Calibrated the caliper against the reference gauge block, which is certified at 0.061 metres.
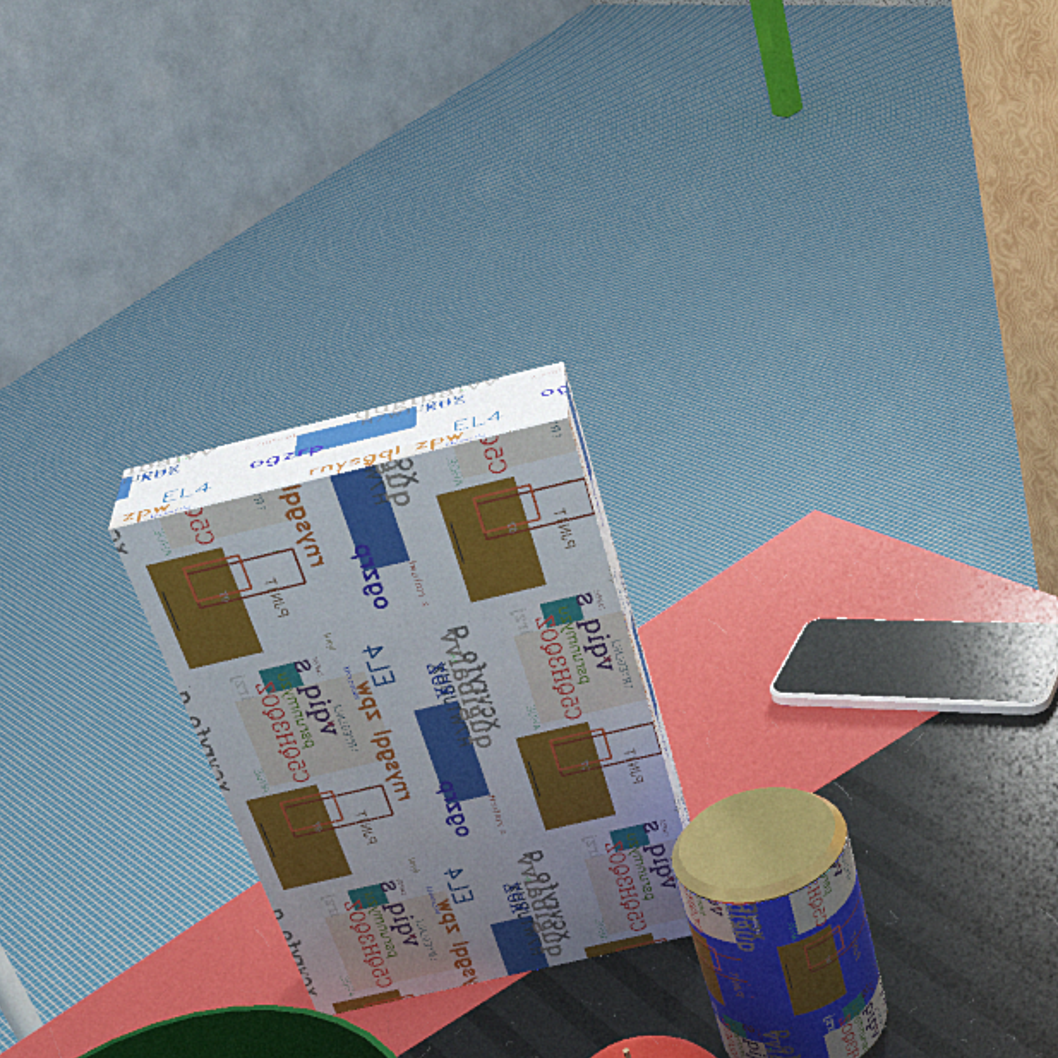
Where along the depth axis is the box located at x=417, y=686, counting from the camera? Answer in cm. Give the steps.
Real span ≈ 19.7 cm
Edge pixels: (207, 758), (638, 638)
Span in the image = √((638 - 207)² + (758 - 638)²) = 447 px
Focal length ≈ 2230 px
Depth = focal length · real span / span in the image = 2230 · 19.7 / 447 = 98.3 cm
